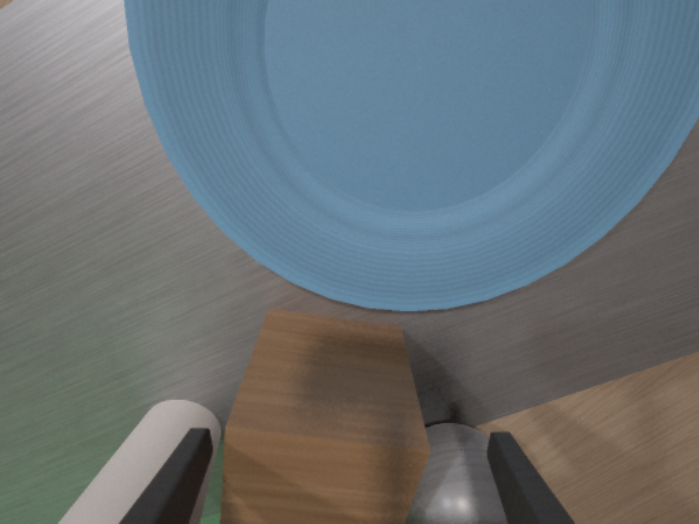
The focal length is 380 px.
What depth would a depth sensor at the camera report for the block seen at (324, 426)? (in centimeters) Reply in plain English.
I'd estimate 13.7 cm.

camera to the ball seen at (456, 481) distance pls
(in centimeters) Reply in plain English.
Around 18.3 cm.

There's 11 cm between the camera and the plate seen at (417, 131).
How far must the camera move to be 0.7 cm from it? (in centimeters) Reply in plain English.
It works out to 10.3 cm.

